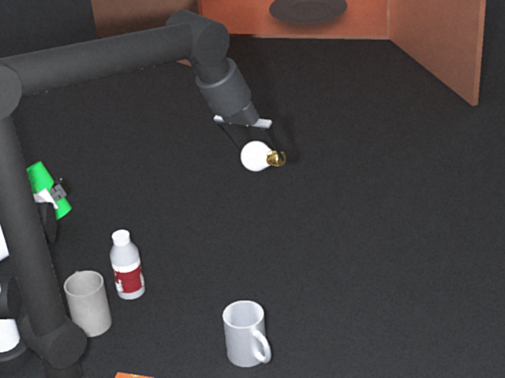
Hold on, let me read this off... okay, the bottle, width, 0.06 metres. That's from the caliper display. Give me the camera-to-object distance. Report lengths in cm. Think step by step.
True span = 6.0 cm, as given
Endpoints: (112, 267), (140, 261)
Apparent span = √((140 − 112)² + (267 − 261)²) = 29 px
Focal length ≈ 940 px
Distance from the camera = focal length × true span / apparent span = 940 × 6.0 / 29 = 194.5 cm
